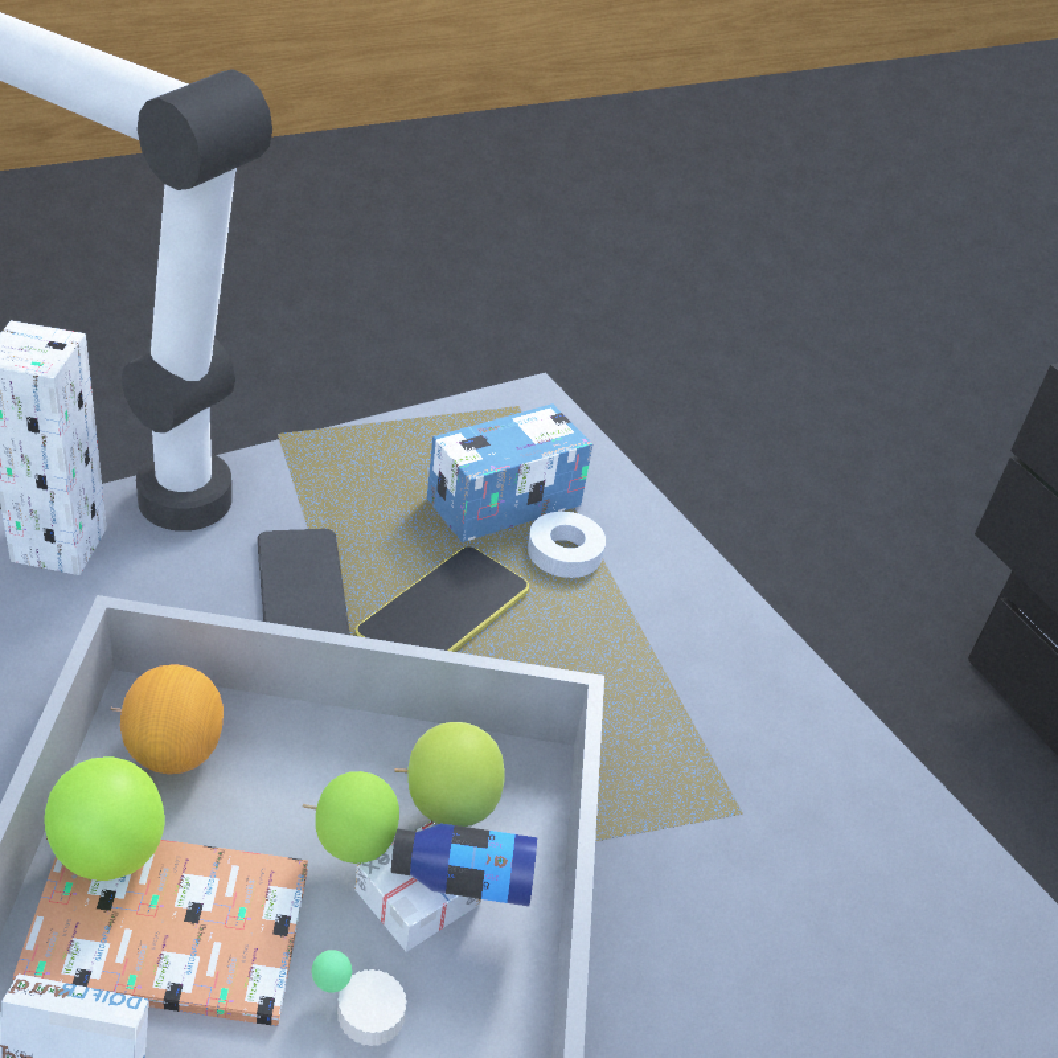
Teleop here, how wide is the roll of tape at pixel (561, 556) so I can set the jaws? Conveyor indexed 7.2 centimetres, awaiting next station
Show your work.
Distance from the camera ≈ 121.7 cm
Endpoints: (529, 538), (603, 550)
Size in pixels = √((603 − 529)² + (550 − 538)²) = 75 px
Focal length ≈ 1350 px
Physical size = distance from the camera × size in pixels ÷ focal length = 121.7 × 75 ÷ 1350 = 6.8 cm
